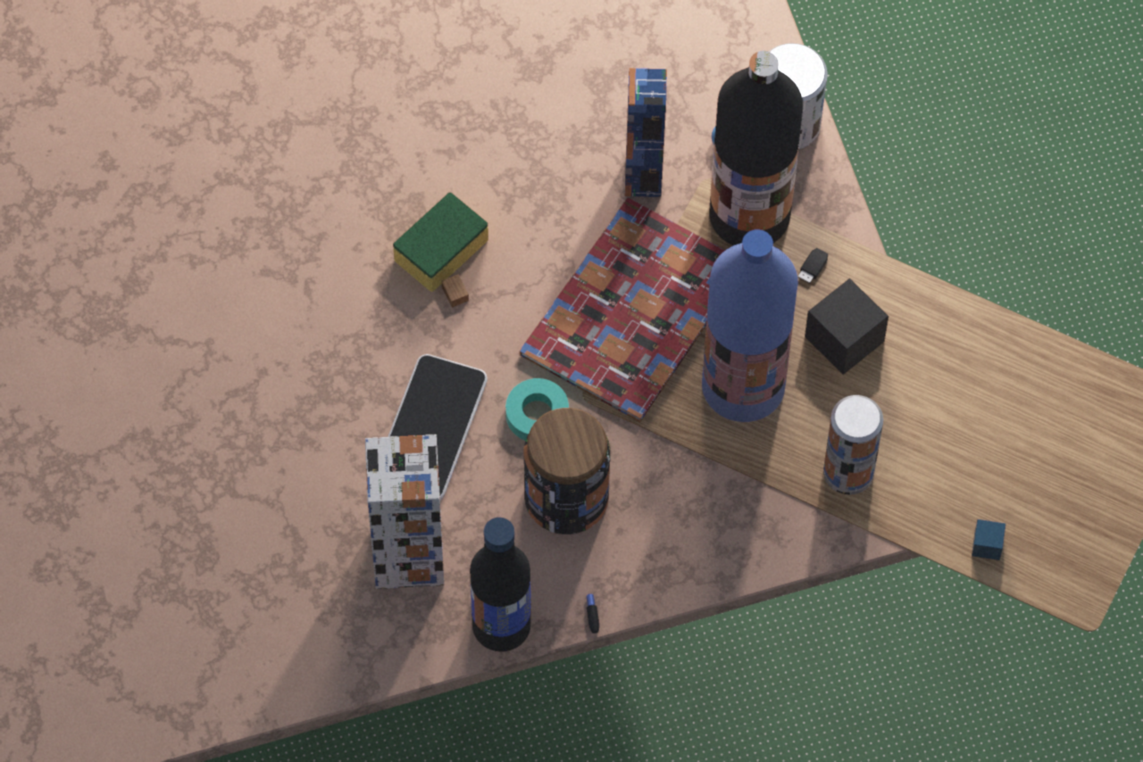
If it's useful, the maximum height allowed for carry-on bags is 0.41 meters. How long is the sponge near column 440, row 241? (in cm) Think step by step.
Distance from the camera ~ 422.3 cm
Edges: (408, 271), (474, 210)
Span in pixels = sqrt((474 - 408)**2 + (271 - 210)**2) = 90 px
Focal length ~ 3980 px
True span = distance from the camera * span in pixels / focal length = 422.3 * 90 / 3980 = 9.5 cm
